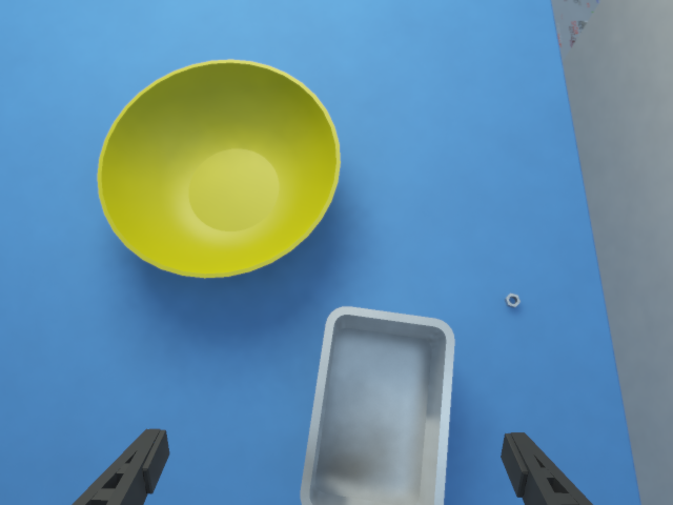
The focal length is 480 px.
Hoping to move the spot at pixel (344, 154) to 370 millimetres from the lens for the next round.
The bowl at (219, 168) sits 411 millimetres from the camera.
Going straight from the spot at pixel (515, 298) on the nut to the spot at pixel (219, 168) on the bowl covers 265 millimetres.
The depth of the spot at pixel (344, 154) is 417 millimetres.
